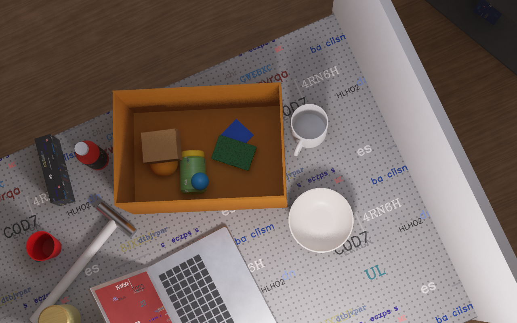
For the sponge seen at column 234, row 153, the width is 0.07m.
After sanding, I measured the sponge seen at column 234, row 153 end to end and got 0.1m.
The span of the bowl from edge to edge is 0.16m.
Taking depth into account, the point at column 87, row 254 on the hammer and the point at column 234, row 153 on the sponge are 0.44m apart.
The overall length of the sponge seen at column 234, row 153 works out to 0.1m.
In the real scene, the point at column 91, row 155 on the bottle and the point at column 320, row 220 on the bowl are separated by 0.58m, point to point.
